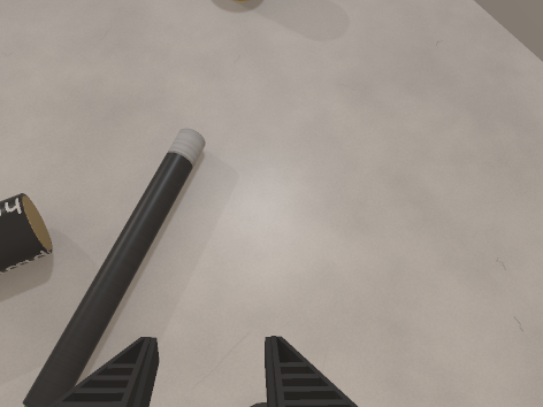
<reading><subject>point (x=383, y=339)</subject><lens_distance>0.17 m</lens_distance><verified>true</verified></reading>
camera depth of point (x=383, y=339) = 0.17 m.
